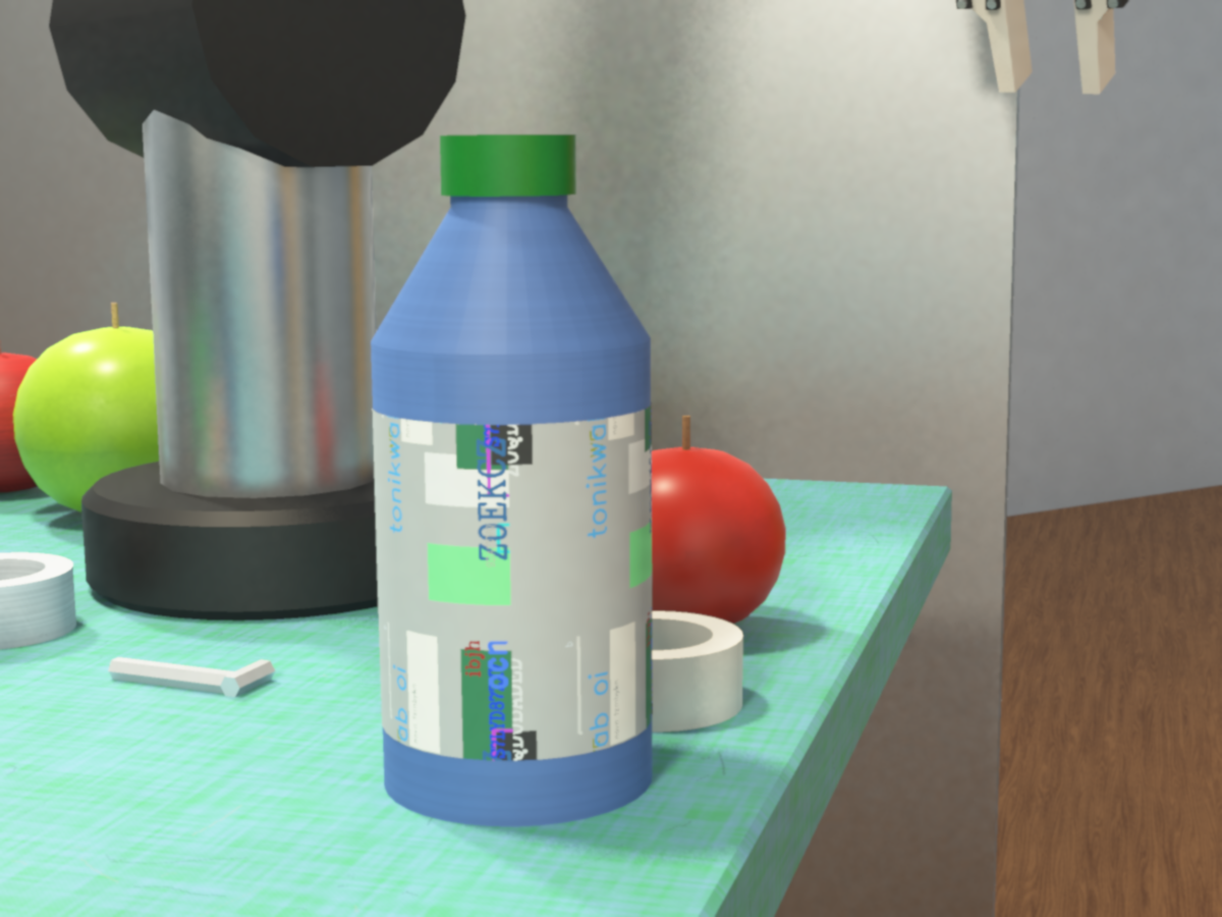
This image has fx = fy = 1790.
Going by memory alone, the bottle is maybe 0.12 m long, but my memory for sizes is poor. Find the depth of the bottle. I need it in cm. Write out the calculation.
Physical span ~ 14.9 cm
Opposite edges: (507, 135), (518, 825)
Apparent span = sqrt((518 - 507)**2 + (825 - 135)**2) = 690 px
Distance = focal length * physical span / apparent span = 1790 * 14.9 / 690 = 38.7 cm
